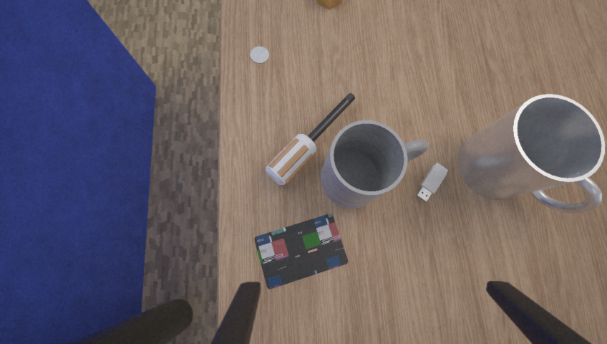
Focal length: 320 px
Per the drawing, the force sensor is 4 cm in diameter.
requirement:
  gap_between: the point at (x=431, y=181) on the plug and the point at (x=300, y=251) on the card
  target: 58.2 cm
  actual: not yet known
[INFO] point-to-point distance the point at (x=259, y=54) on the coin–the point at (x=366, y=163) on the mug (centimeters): 18
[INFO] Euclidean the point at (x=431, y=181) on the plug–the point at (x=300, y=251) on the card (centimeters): 16
